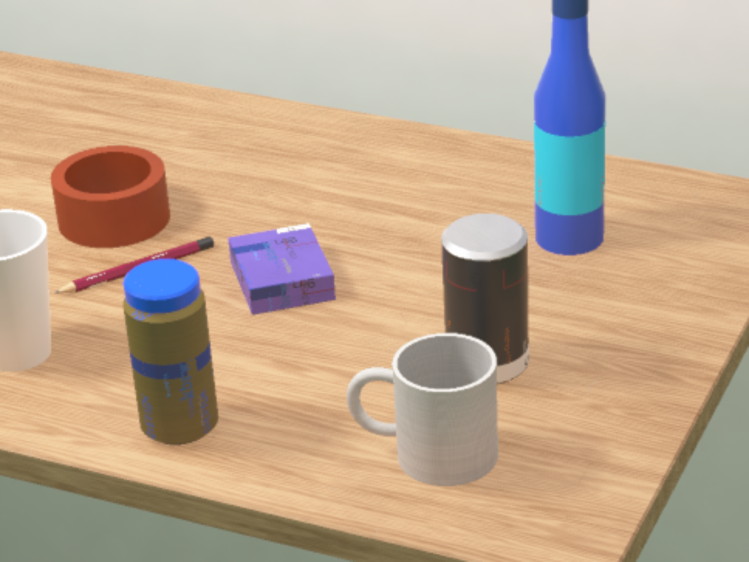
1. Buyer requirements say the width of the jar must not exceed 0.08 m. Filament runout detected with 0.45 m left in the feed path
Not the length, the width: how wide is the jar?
0.06 m
